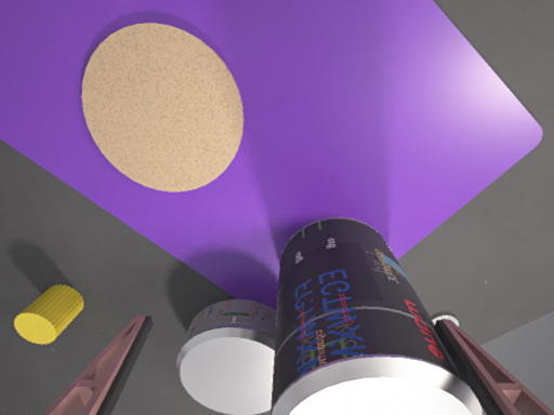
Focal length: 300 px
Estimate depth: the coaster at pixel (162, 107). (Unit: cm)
16 centimeters.
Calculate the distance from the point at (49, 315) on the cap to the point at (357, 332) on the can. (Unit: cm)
21 centimeters.
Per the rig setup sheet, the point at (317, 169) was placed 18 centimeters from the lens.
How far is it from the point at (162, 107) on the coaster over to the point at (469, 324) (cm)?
26 centimeters.
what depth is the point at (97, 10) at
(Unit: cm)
15 centimeters.
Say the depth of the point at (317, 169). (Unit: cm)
18 centimeters.
